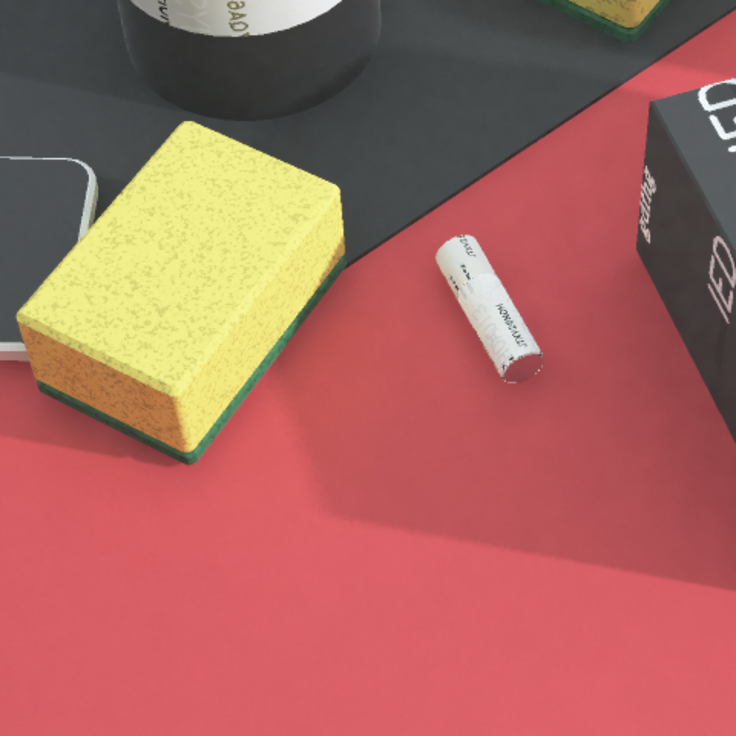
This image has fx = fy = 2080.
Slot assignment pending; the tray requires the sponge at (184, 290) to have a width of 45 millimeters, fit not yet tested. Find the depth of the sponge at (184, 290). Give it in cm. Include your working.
Real size: about 6.7 cm
Edge pixels: (98, 220), (277, 356)
Size in the image = sqrt((277 - 98)^2 + (356 - 220)^2) = 225 px
Depth = focal length * real size / size in the image = 2080 * 6.7 / 225 = 61.9 cm
